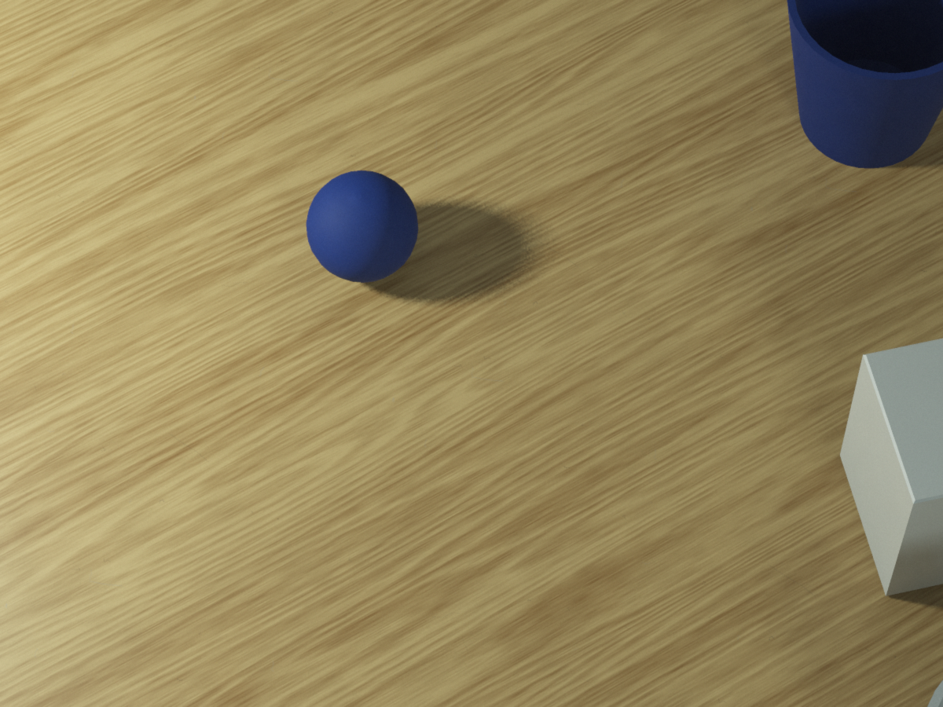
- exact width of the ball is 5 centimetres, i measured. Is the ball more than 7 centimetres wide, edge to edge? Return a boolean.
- False
